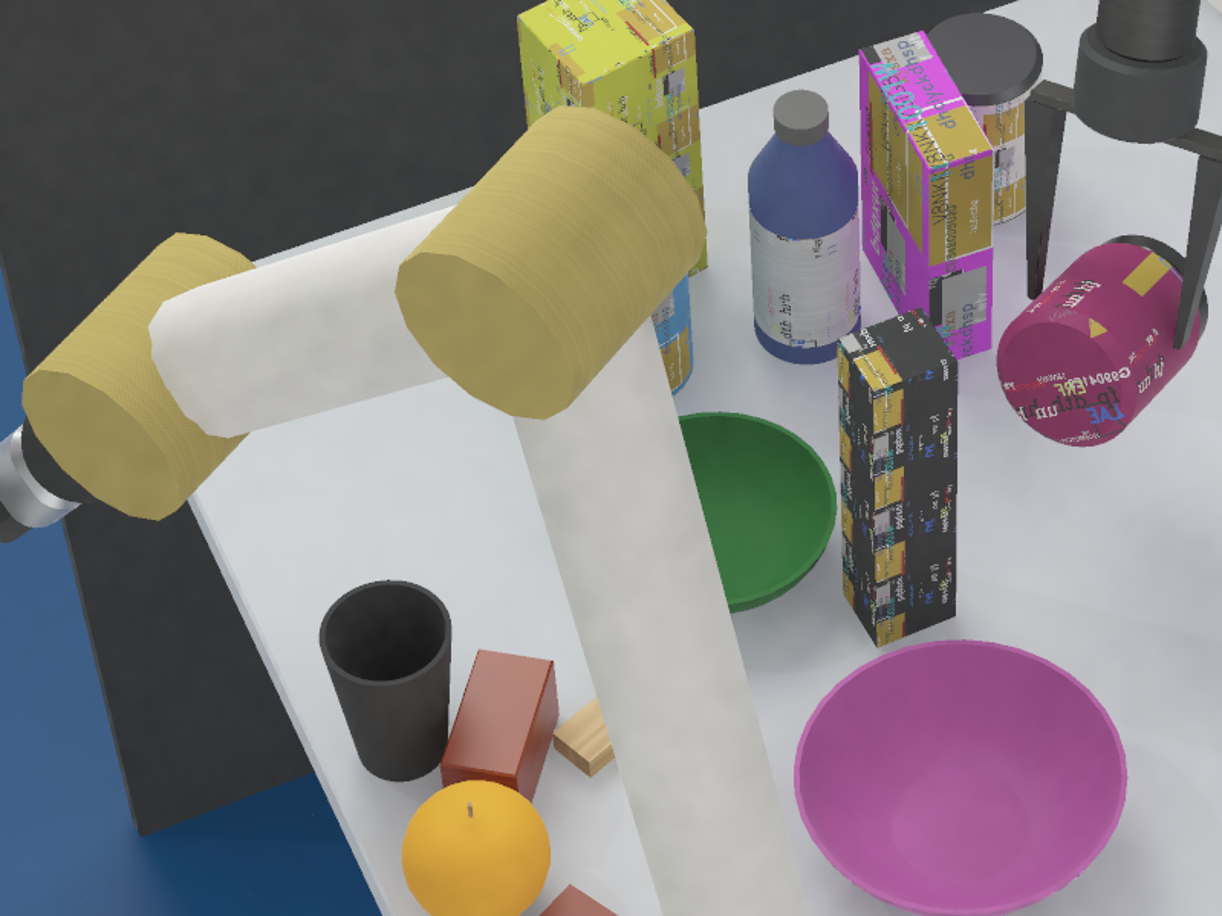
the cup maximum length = 11 centimetres
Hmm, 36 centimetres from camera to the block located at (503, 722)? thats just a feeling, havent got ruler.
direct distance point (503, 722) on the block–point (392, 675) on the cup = 8 centimetres
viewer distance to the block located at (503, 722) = 222 centimetres
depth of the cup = 226 centimetres
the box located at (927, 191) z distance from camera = 234 centimetres
